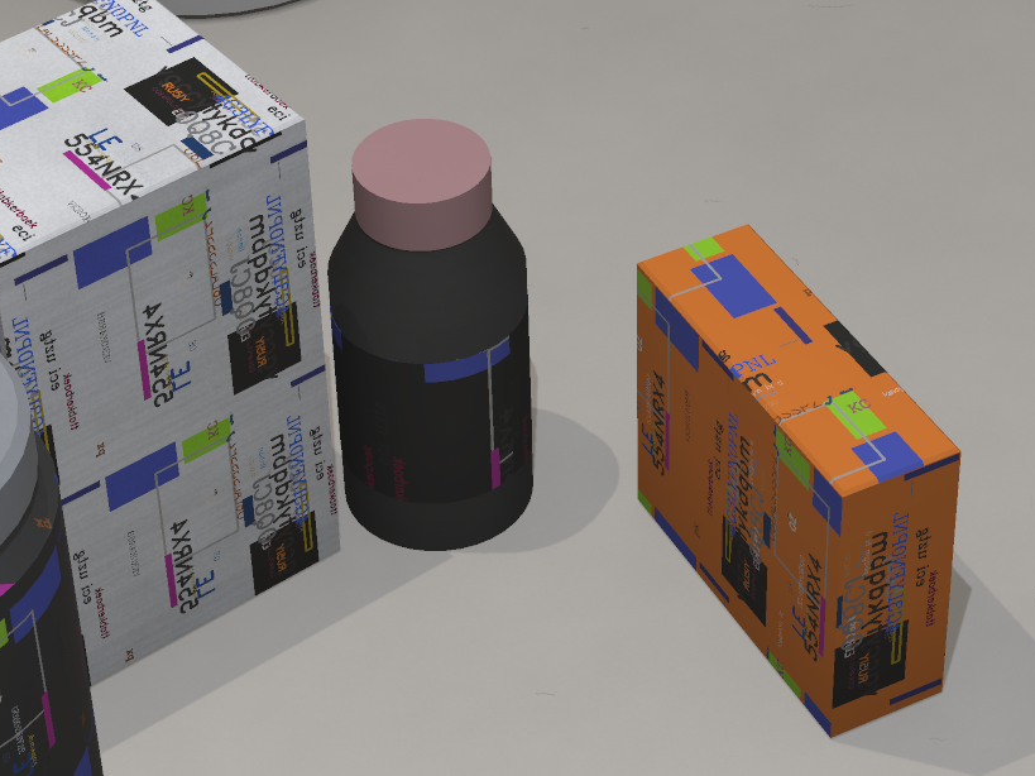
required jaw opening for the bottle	43mm.
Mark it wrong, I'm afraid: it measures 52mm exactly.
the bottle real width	52mm.
